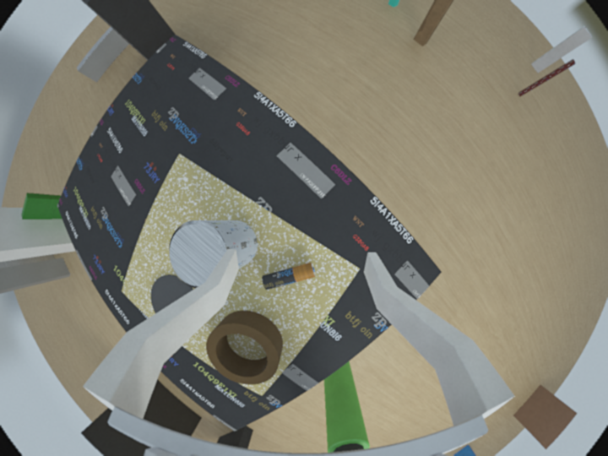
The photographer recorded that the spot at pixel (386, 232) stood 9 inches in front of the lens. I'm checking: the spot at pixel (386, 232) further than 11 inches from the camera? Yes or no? no
